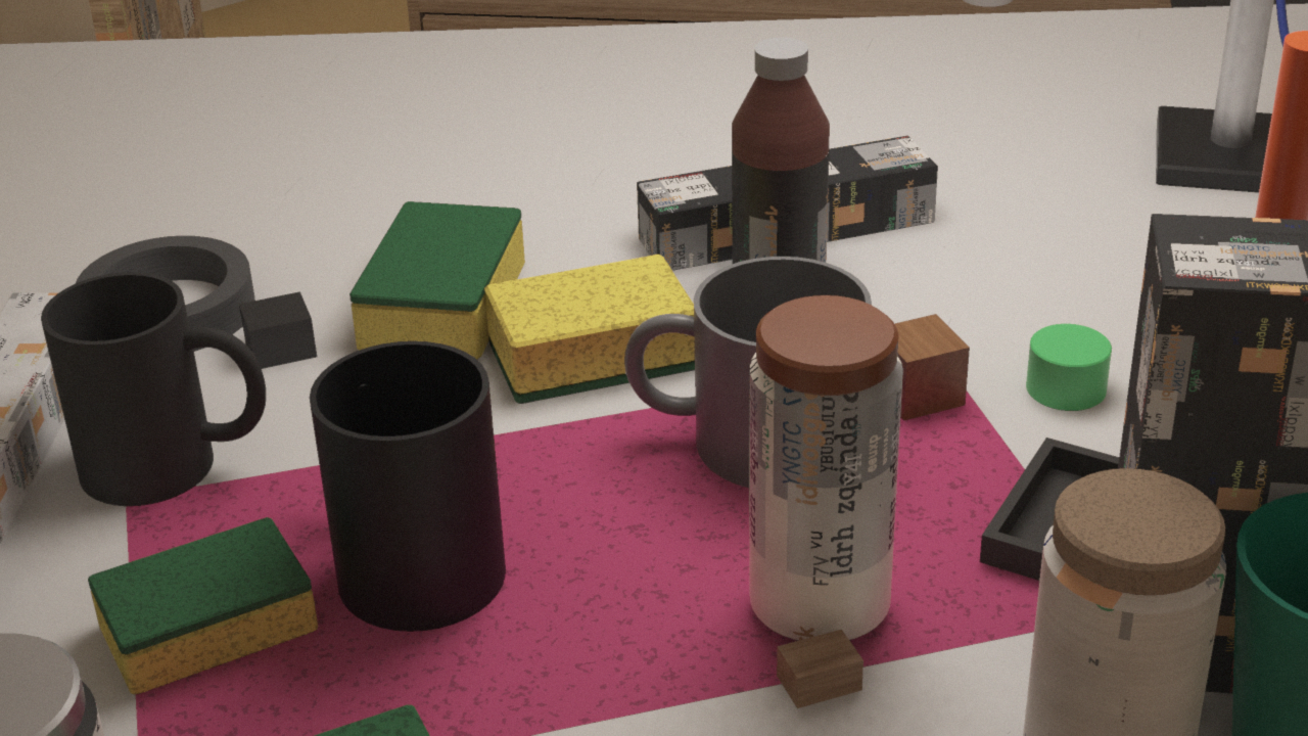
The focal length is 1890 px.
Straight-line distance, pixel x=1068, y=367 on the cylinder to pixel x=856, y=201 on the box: 21.9 centimetres.
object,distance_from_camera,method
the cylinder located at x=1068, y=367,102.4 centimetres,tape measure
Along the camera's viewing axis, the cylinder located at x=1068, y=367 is 102.4 centimetres out.
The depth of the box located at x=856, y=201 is 119.5 centimetres.
